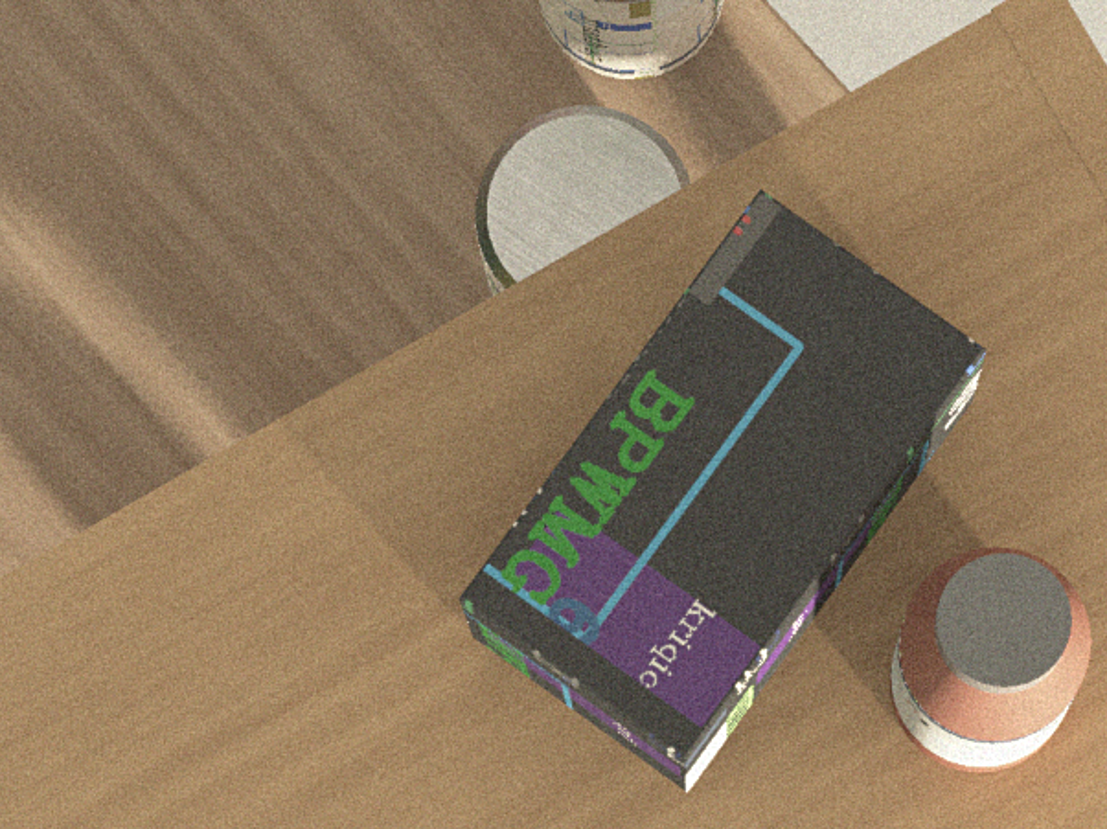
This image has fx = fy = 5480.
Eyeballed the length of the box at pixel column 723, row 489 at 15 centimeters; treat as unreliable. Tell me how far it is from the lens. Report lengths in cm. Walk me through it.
Actual size ~ 12.5 cm
Endpoints: (566, 703), (880, 274)
Apparent size = sqrt((880 - 566)**2 + (703 - 274)**2) = 532 px
Distance = focal length * actual size / apparent size = 5480 * 12.5 / 532 = 128.8 cm
